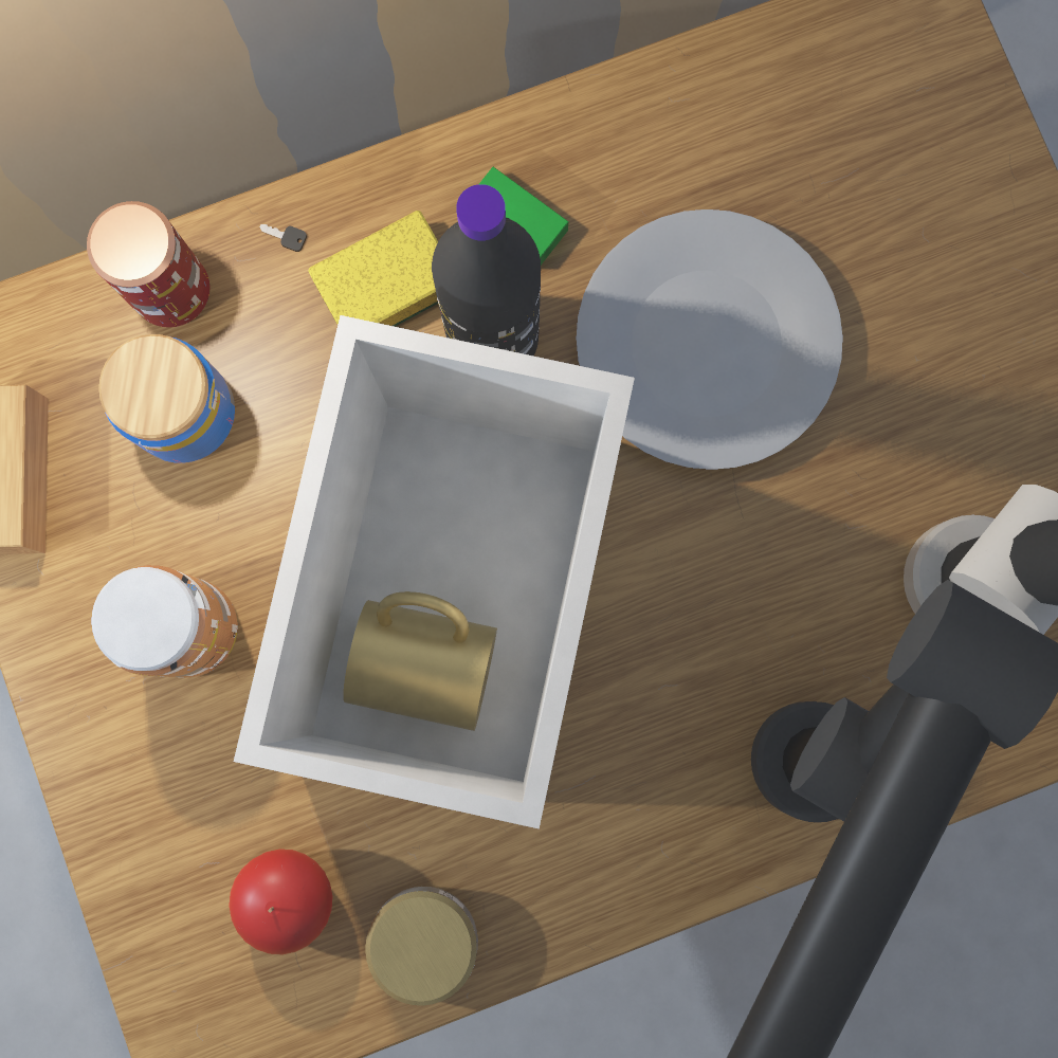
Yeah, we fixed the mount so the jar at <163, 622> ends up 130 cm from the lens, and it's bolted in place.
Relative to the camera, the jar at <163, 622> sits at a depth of 130 cm.
